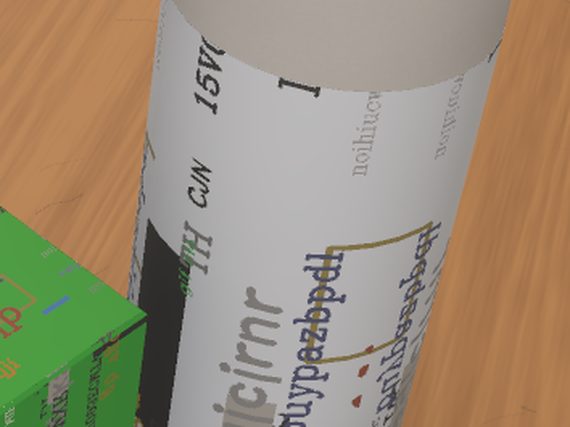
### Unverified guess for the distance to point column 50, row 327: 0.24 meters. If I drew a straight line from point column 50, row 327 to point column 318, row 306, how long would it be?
approximately 0.052 meters

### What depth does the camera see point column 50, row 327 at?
approximately 0.331 meters

